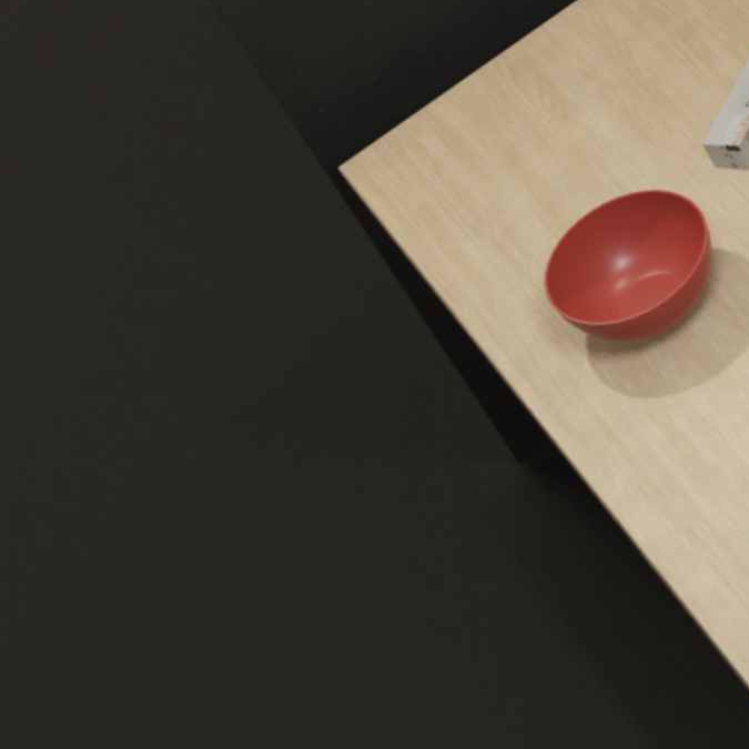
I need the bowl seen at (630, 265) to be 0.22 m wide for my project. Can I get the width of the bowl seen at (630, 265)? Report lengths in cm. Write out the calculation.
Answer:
Depth ~ 384.8 cm
Edge pixels: (570, 323), (697, 208)
Span in pixels = sqrt((697 - 570)**2 + (323 - 208)**2) = 171 px
Focal length ~ 3780 px
Real span = depth * span in pixels / focal length = 384.8 * 171 / 3780 = 17.4 cm
